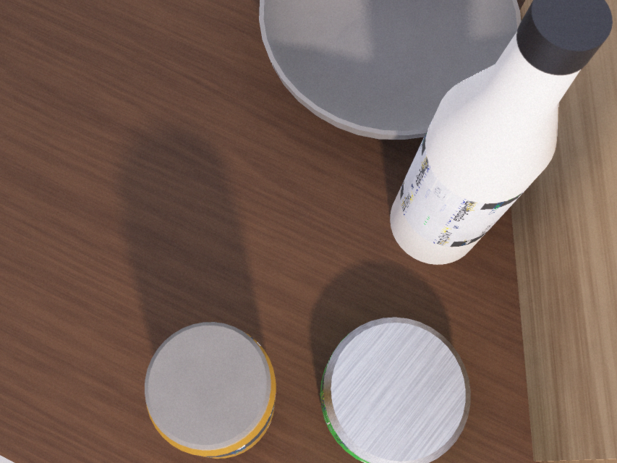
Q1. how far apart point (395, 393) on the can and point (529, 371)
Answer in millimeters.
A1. ~94 mm

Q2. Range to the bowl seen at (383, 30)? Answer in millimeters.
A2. Its depth is about 520 mm.

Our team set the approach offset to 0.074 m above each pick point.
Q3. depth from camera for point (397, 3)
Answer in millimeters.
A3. Roughly 526 mm from the viewpoint.

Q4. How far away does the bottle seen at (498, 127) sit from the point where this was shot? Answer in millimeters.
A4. I'd say 314 mm.

